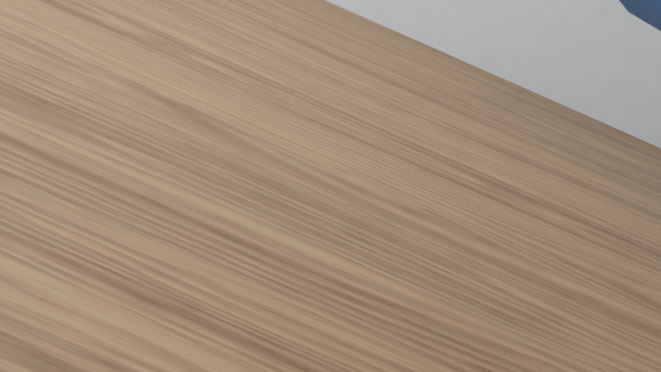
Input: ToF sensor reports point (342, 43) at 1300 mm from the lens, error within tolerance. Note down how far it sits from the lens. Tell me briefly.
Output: That's given as 1300 mm.
